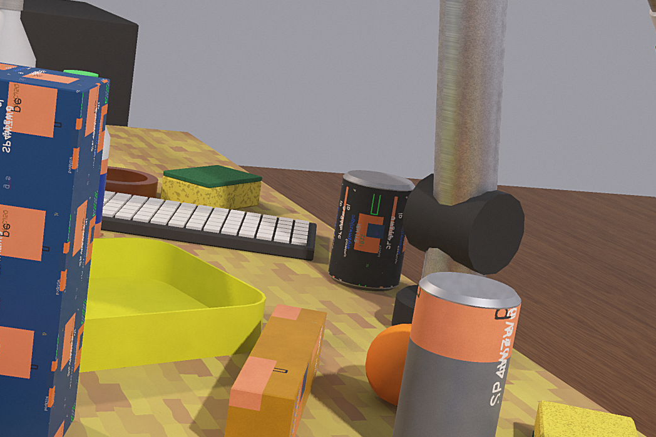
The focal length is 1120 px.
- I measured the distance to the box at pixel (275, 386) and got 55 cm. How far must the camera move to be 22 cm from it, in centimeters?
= 33
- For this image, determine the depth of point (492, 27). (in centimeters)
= 71.2
